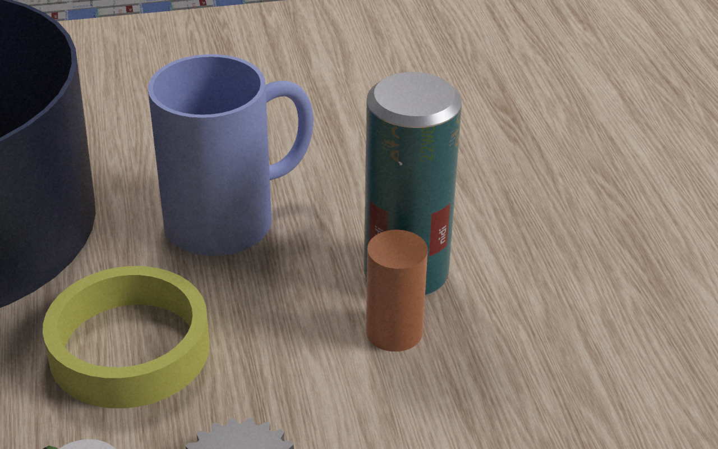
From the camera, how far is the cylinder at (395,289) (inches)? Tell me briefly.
Roughly 26.6 in.
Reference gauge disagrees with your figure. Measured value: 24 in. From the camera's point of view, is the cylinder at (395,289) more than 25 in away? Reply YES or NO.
NO
